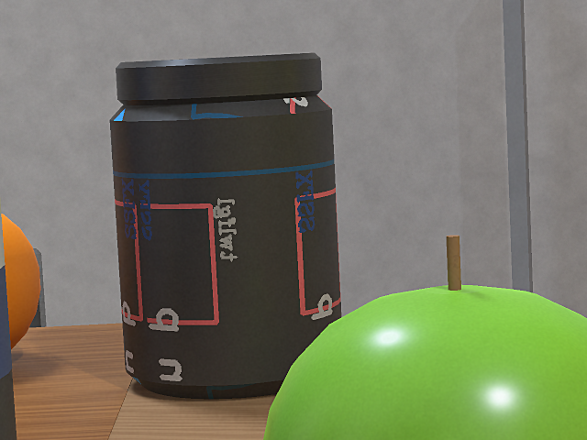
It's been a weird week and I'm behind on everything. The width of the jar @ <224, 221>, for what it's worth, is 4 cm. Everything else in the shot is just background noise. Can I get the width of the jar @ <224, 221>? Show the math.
True span ~ 4.0 cm (from the question)
Answer: 4.0 cm
